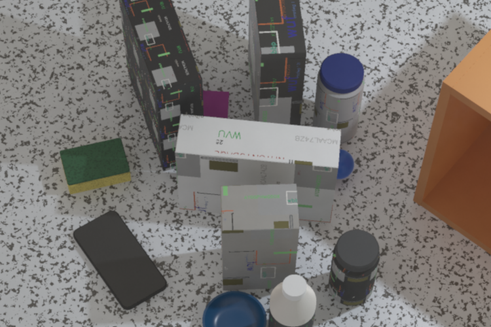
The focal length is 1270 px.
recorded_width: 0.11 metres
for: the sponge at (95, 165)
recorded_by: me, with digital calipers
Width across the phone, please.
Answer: 0.09 metres
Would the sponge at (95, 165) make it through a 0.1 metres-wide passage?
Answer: no
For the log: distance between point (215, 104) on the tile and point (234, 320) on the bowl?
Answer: 0.44 metres
